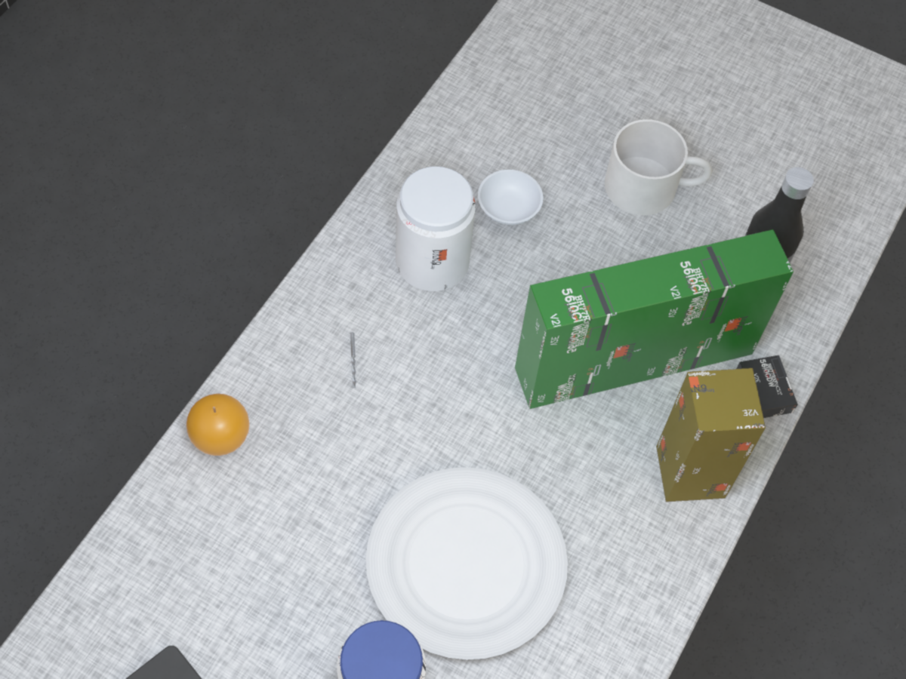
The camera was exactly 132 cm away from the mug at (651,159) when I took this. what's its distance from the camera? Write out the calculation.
Depth = 132.0 cm, as given
So the depth is 132.0 cm.
